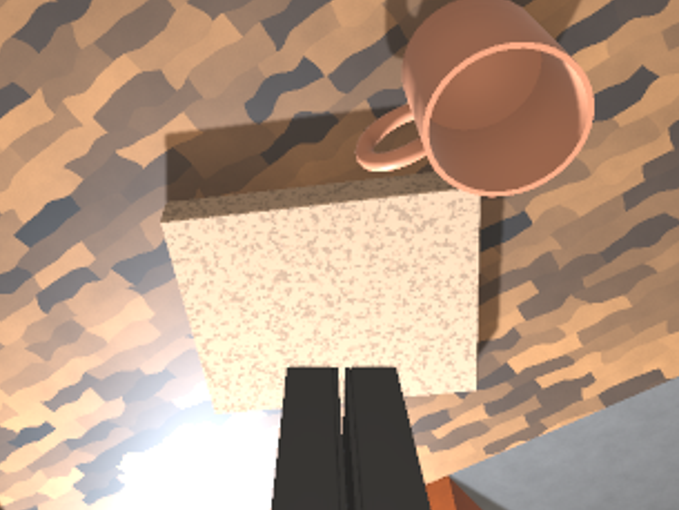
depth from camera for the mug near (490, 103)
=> 16 in
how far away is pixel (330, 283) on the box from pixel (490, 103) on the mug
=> 6 in
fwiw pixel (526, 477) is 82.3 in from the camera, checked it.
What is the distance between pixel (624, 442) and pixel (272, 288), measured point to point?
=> 72.3 in
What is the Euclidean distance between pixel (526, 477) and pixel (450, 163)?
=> 75.5 in
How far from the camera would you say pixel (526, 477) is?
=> 82.3 in
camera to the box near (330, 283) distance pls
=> 17.9 in
